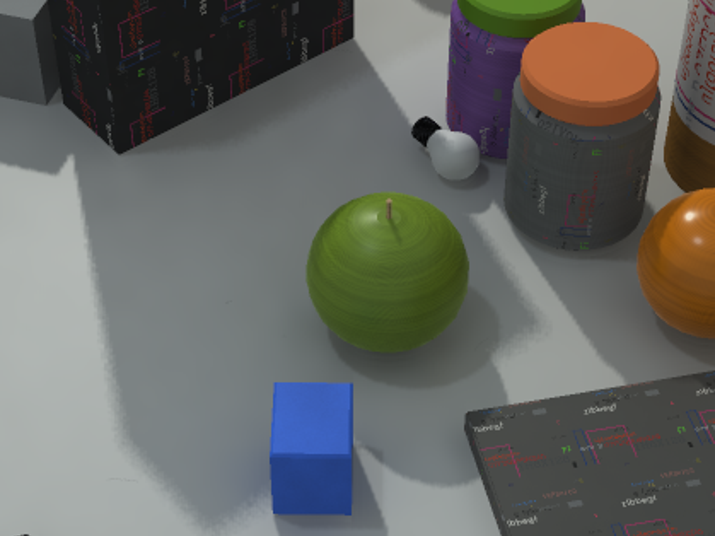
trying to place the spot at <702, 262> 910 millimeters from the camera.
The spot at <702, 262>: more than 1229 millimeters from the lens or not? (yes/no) No
